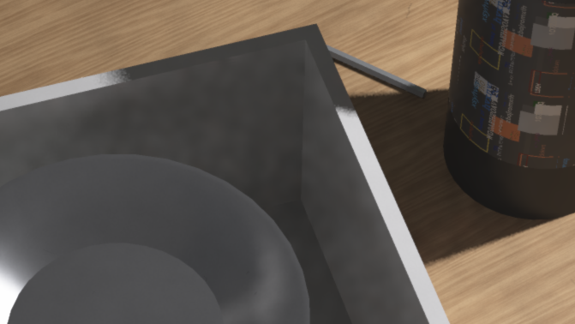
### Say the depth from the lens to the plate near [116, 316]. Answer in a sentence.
In camera coordinates, the plate near [116, 316] has a depth of 960mm.

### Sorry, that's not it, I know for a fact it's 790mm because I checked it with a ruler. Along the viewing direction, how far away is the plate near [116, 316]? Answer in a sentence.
In camera coordinates, the plate near [116, 316] has a depth of 790mm.

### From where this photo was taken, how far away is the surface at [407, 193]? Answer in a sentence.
The camera is separated from the surface at [407, 193] by 913mm.

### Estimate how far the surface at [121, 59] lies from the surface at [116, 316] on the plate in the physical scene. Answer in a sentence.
Taking depth into account, the surface at [116, 316] on the plate and the surface at [121, 59] are 194mm apart.

